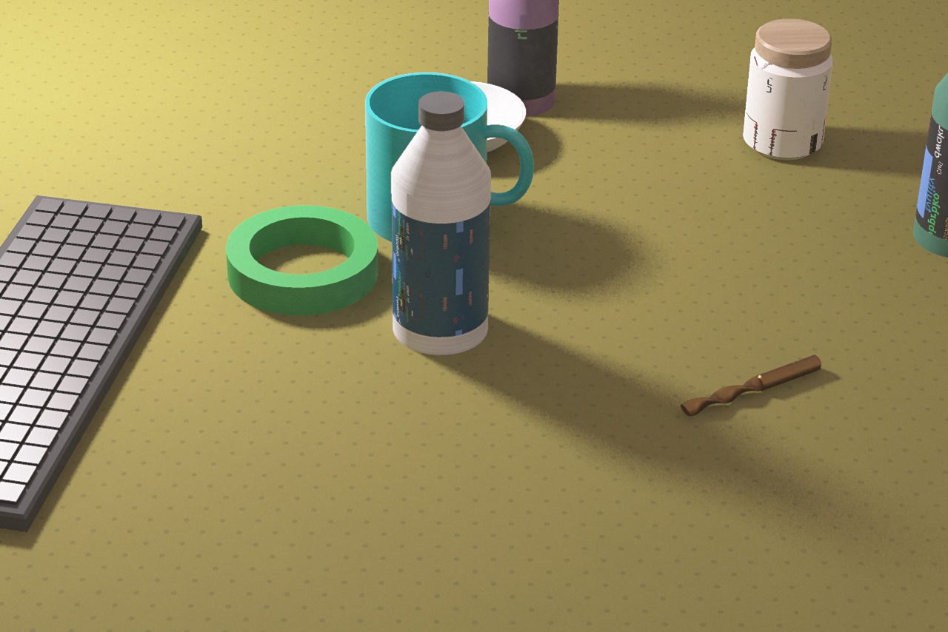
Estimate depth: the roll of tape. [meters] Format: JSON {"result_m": 1.5}
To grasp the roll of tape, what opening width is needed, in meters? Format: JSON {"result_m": 0.1}
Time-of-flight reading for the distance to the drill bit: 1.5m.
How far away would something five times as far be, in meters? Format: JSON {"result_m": 7.5}
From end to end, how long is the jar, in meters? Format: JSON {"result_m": 0.1}
